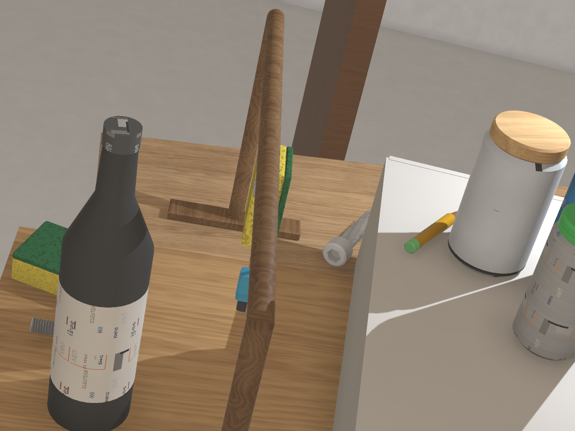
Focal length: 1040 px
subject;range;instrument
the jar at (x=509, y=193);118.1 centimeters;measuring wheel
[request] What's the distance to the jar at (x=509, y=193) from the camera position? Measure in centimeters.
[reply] 118.1 centimeters
